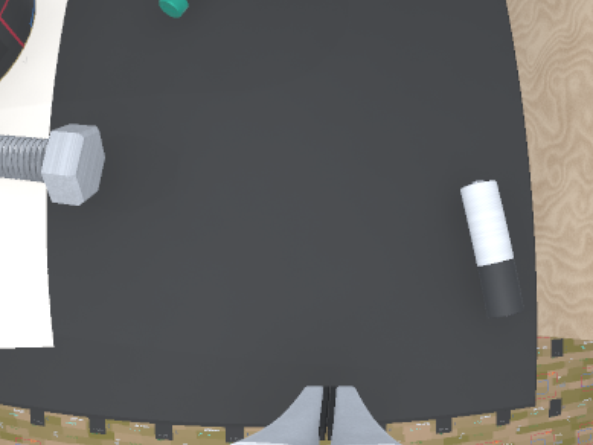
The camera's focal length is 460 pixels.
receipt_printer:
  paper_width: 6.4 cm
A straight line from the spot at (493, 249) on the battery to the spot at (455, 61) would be 8.3 cm long.
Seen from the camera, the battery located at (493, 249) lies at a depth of 15.2 cm.
